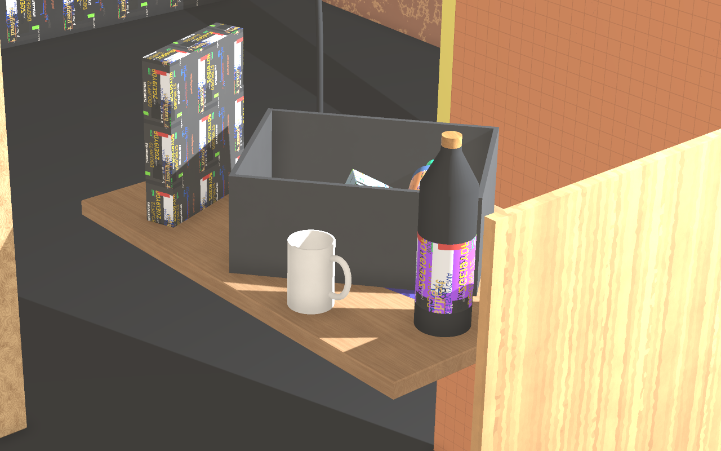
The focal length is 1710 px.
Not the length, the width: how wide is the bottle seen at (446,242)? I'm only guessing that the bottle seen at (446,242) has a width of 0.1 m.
I'd say 0.09 m.
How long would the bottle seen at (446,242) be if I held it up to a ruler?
Roughly 0.32 m at its longest.
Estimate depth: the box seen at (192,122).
Roughly 2.87 m from the viewpoint.
